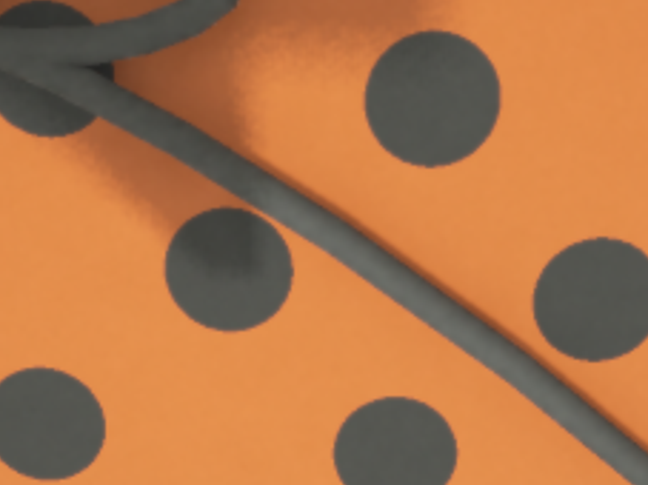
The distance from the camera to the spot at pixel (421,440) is 20.2 cm.
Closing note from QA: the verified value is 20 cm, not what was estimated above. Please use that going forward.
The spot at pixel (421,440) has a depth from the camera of 20 cm.
